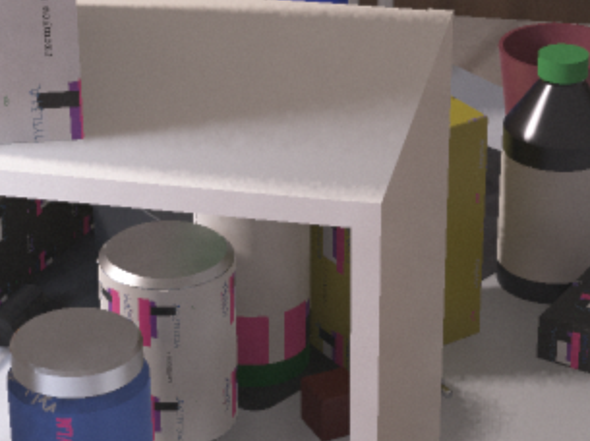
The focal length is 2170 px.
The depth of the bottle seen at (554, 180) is 51.2in.
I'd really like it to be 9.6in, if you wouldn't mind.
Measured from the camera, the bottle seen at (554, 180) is 51.2in away.
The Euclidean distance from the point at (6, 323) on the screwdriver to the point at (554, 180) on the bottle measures 13.3in.
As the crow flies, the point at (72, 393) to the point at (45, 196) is 6.5in.
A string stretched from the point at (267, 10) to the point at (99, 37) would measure 3.2in.
